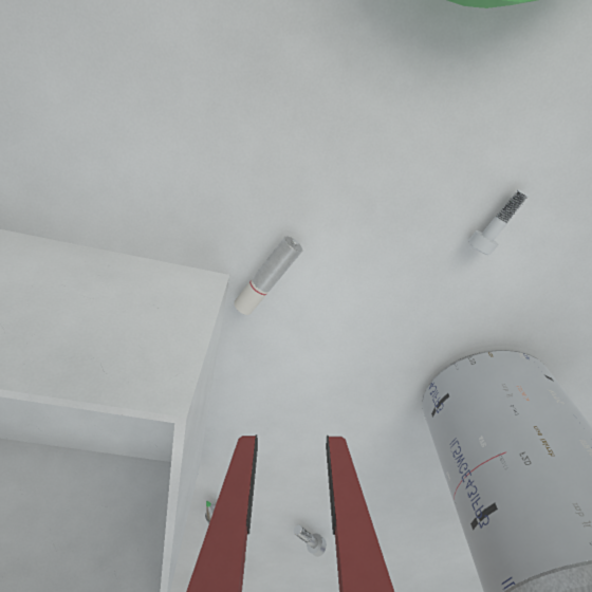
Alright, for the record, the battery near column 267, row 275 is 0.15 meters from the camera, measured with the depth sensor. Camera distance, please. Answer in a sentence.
The answer is 0.15 meters.
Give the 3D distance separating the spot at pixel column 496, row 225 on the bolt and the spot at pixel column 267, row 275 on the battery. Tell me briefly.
Straight line: 0.086 meters.
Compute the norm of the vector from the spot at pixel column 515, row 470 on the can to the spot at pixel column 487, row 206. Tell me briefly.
Straight line: 0.094 meters.
